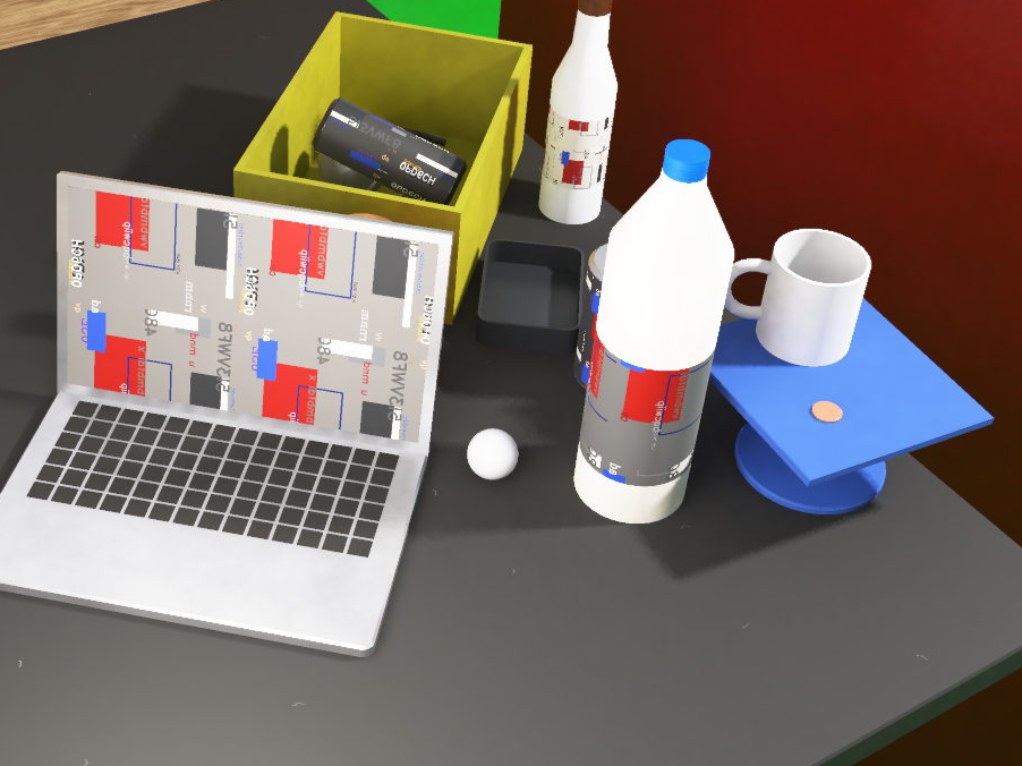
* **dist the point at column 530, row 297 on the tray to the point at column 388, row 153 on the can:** 0.18 m
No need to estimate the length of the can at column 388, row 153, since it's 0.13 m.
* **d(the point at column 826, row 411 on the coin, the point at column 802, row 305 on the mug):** 0.08 m
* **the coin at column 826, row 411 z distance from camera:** 1.19 m
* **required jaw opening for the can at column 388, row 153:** 0.05 m
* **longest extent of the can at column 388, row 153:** 0.13 m
